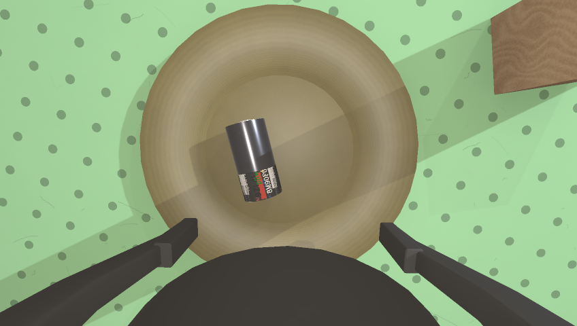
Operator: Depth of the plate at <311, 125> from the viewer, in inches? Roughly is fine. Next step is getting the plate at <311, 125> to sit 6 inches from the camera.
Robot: 7 inches
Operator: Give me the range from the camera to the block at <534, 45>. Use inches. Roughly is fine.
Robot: 5 inches
